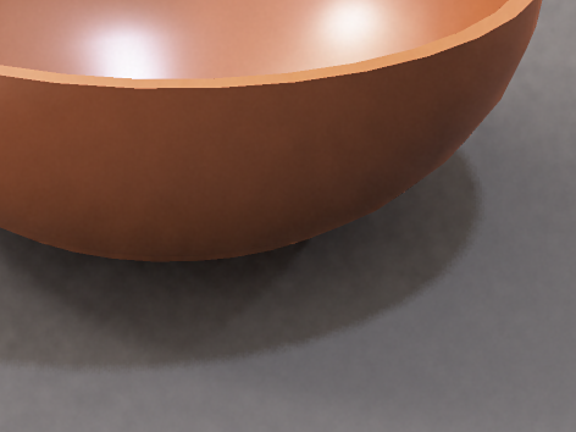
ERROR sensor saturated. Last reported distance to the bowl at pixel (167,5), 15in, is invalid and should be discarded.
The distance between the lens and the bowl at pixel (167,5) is 12in.
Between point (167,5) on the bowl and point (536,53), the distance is 3in.
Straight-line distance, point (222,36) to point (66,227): 3in.
